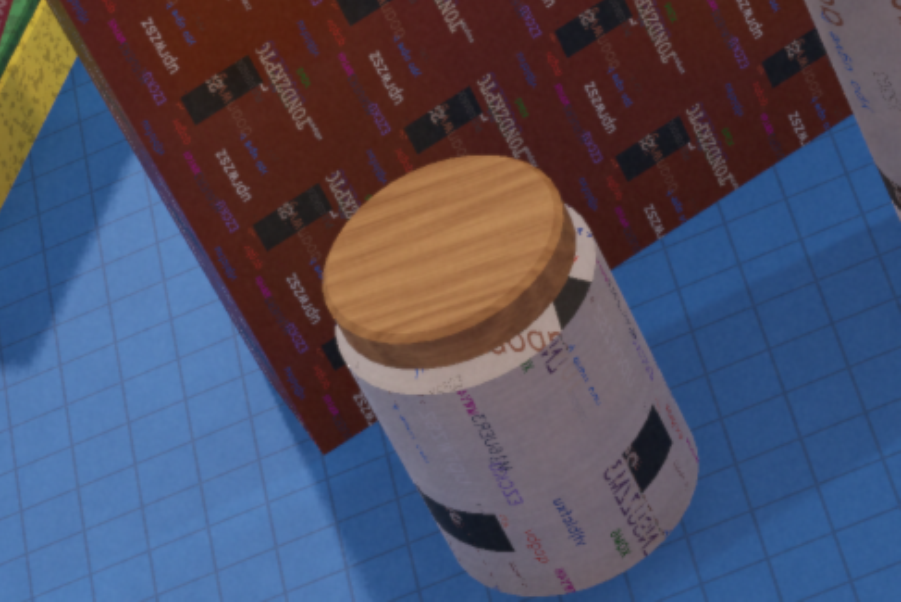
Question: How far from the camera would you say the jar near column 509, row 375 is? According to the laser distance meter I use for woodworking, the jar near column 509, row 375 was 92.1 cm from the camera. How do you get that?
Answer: Depth ≈ 92.1 cm (your figure)
There's nothing to calculate: the depth is 92.1 cm.
